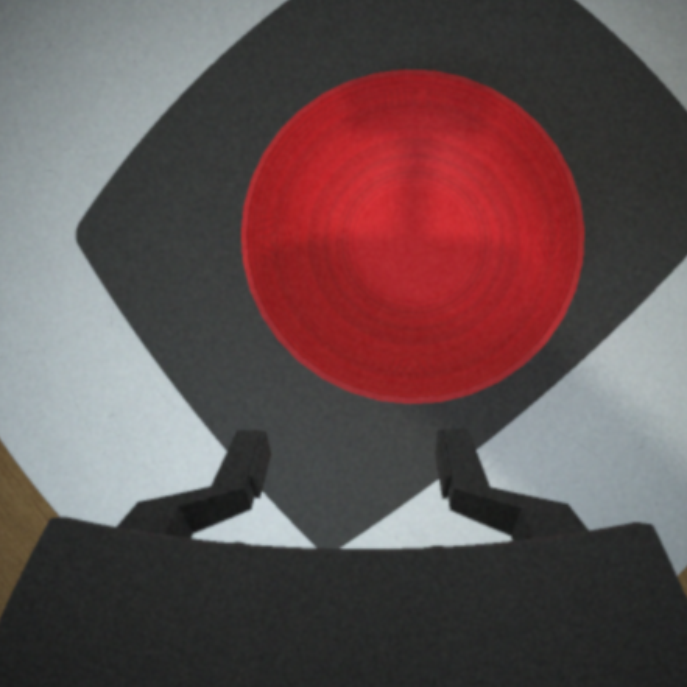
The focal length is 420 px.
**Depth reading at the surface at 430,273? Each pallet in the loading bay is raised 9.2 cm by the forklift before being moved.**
25.1 cm.

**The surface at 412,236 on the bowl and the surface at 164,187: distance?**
19.4 cm.

